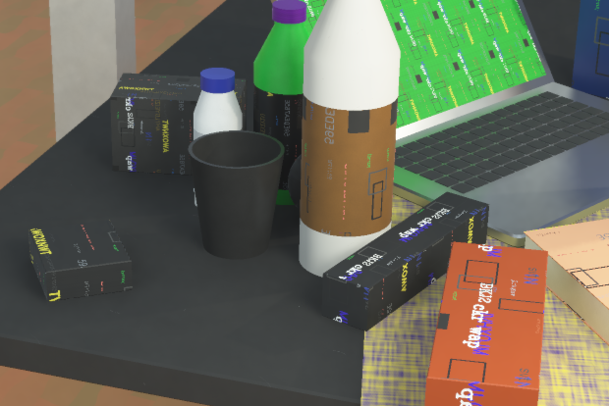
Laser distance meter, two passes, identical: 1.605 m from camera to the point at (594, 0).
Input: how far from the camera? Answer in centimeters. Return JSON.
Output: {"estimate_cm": 160.5}
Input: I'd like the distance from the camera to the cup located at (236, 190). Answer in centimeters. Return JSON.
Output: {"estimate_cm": 124.1}
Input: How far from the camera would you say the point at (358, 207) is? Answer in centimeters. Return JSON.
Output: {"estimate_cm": 122}
